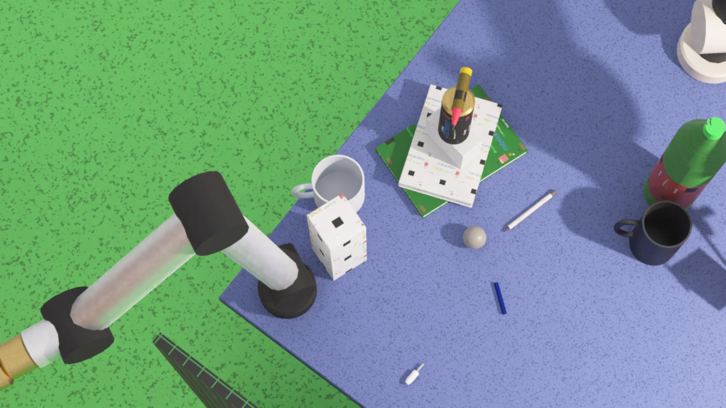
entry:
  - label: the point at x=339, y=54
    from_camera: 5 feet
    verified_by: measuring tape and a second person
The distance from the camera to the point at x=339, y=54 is 5 feet.
